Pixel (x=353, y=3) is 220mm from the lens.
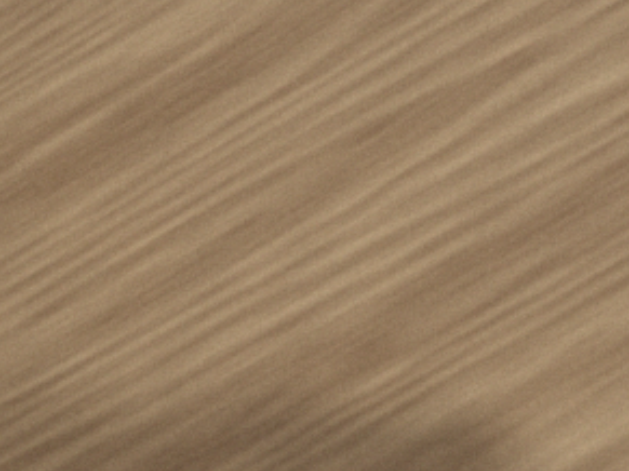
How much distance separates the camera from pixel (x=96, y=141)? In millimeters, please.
226mm
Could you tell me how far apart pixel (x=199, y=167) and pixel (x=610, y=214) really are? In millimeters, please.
88mm
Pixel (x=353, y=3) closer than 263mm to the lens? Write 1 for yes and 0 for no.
1
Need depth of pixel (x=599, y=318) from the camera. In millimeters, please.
176mm
